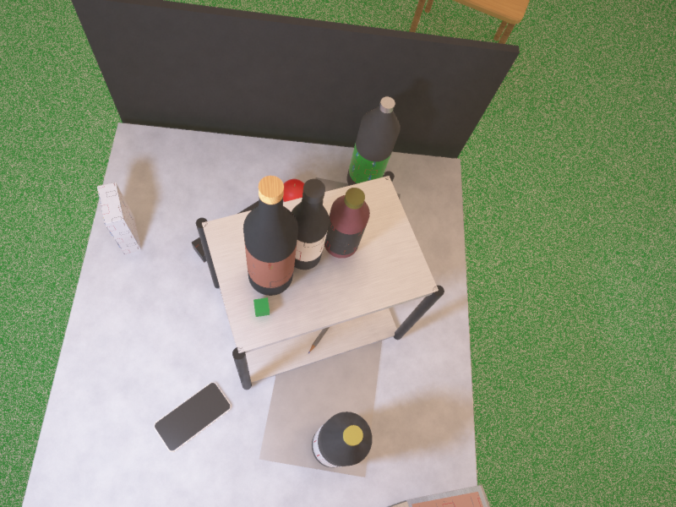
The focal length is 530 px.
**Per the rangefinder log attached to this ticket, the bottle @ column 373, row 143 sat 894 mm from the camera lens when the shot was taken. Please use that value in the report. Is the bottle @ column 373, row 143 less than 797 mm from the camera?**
Nope.

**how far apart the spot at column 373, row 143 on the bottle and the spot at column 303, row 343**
362 mm

